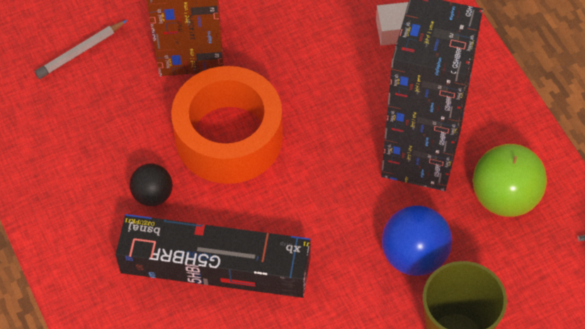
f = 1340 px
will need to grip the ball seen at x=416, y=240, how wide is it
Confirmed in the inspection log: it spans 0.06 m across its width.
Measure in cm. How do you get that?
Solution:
Physical size ≈ 6.0 cm, as given
Answer: 6.0 cm
